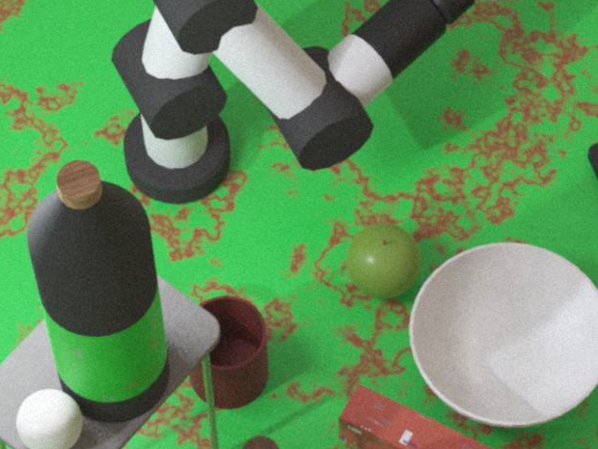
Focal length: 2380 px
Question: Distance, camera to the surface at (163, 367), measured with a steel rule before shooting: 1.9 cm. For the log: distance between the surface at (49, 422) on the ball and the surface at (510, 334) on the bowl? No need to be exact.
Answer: Close to 0.5 m.

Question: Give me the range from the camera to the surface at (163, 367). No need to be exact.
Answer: It looks closer to 1.9 m, so I'd double-check that 1.9 cm.

